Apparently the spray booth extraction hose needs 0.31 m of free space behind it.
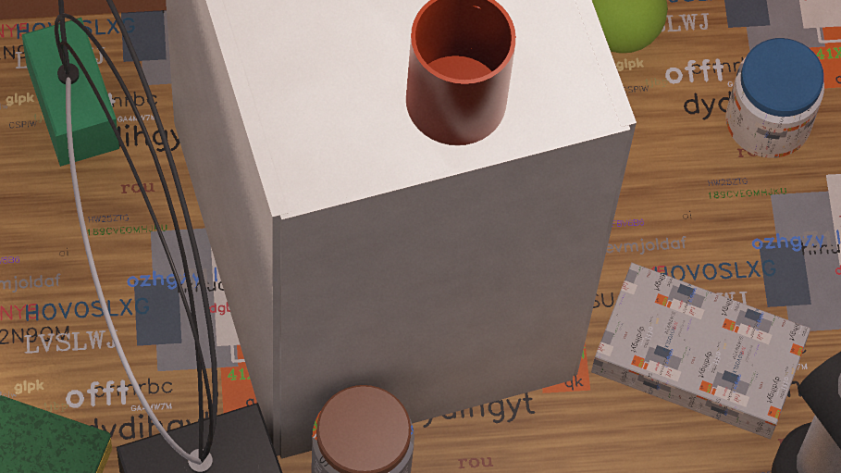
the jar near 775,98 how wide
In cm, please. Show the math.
Depth ≈ 271.1 cm
Edge pixels: (734, 84), (817, 111)
Apparent span = √((817 - 734)² + (111 - 84)²) = 87 px
Focal length ≈ 3180 px
True span = depth · apparent span / focal length = 271.1 · 87 / 3180 = 7.4 cm
